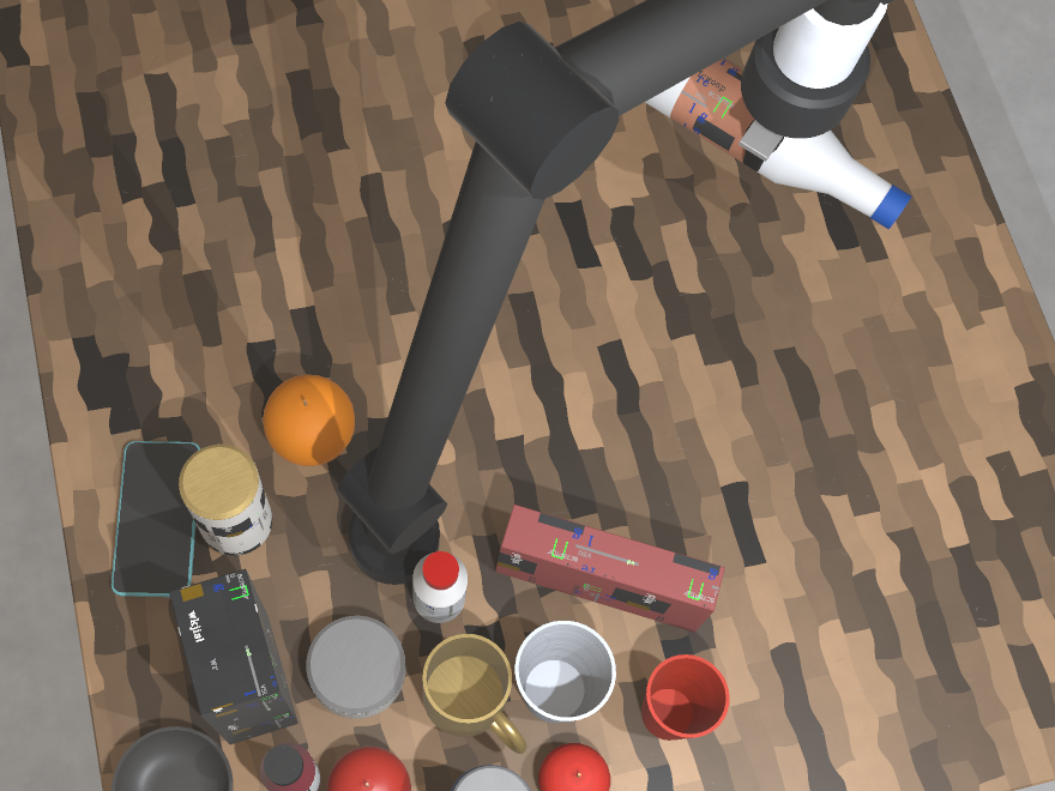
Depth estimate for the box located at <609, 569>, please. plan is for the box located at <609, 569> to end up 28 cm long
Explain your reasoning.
Actual size ≈ 18.4 cm
Edges: (503, 538), (716, 601)
Size in pixels = sqrt((716 - 503)^2 + (601 - 538)^2) = 222 px
Focal length ≈ 1380 px
Depth = focal length * actual size / size in pixels = 1380 * 18.4 / 222 = 114.4 cm
